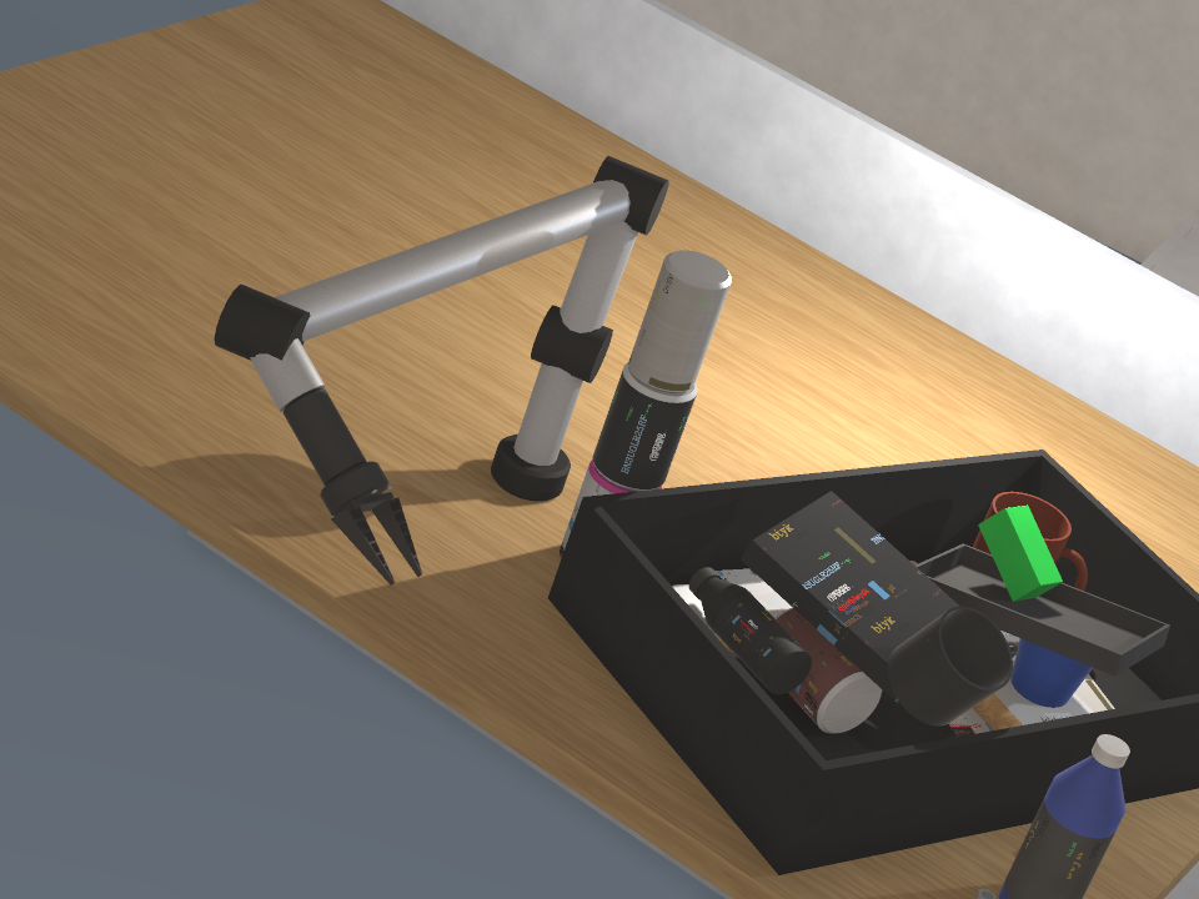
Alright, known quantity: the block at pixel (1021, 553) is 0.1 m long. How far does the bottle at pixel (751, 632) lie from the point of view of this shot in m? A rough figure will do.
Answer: 3 m
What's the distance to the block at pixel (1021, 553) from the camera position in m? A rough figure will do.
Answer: 3.1 m
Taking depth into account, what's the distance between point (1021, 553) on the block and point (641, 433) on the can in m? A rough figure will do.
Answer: 0.5 m
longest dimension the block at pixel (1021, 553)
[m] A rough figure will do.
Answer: 0.1 m
